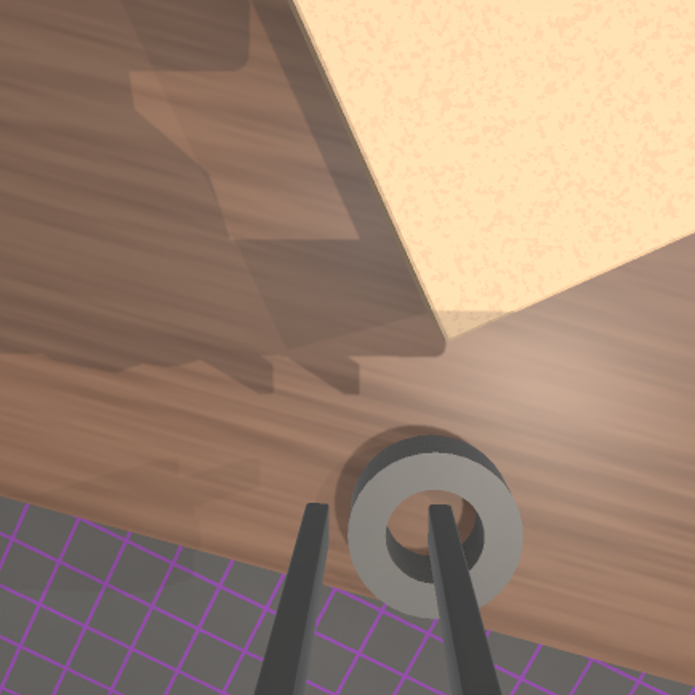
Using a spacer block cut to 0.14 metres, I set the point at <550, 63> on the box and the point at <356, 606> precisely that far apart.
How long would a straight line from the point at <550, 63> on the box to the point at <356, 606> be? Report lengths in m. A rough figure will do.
0.14 metres
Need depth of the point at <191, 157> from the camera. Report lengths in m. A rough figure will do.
0.16 metres
